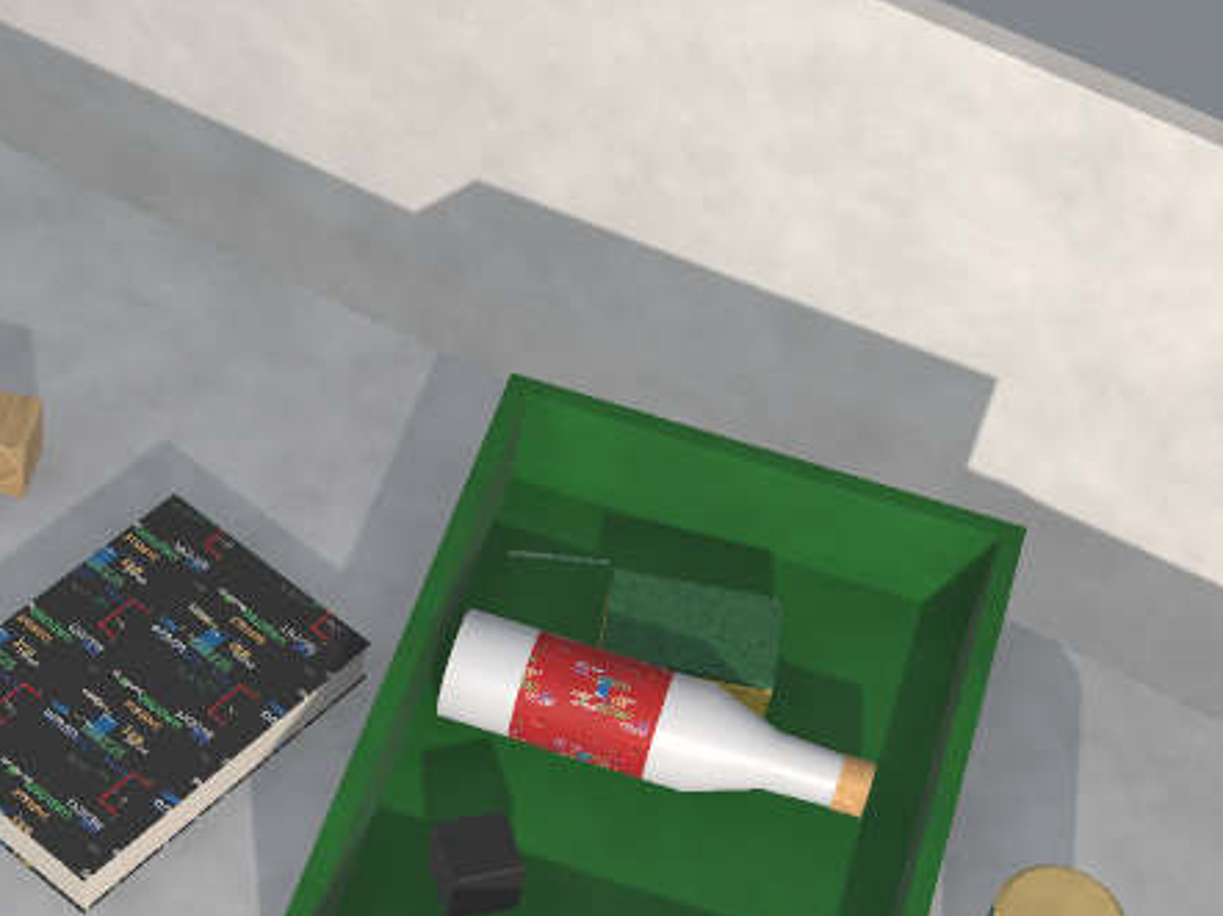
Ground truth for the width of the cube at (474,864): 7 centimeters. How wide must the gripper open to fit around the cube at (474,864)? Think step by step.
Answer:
Physical size ≈ 7.0 cm (given)
So the width is 7.0 cm.
